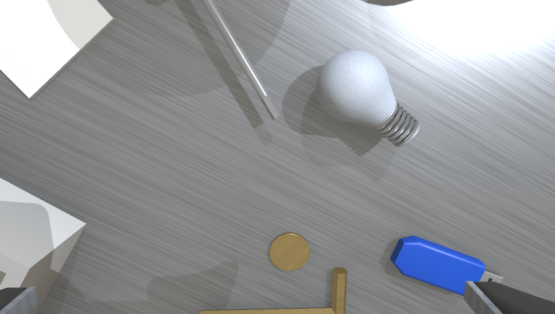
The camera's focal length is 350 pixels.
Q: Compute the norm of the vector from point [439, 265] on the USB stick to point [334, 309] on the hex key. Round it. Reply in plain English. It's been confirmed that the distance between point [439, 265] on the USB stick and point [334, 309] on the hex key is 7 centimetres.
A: Straight-line distance, point [439, 265] on the USB stick to point [334, 309] on the hex key: 7 centimetres.
